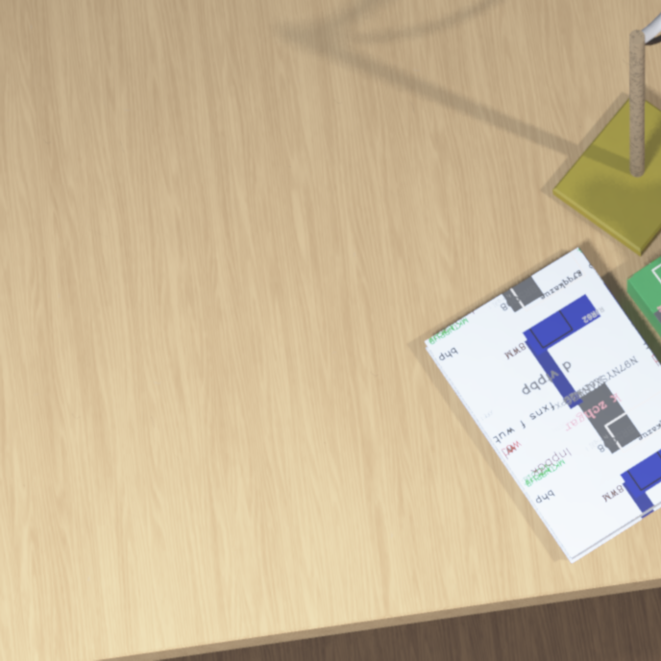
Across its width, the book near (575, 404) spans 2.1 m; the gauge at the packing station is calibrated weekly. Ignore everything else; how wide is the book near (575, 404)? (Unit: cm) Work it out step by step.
2.1 m can't be right, so I'll go by the picture.
Depth ≈ 324.4 cm
Edge pixels: (498, 455), (652, 351)
Apparent size = √((652 − 498)² + (455 − 351)²) = 186 px
Focal length ≈ 3890 px
Actual size = depth × apparent size ÷ focal length = 324.4 × 186 ÷ 3890 = 15.5 cm
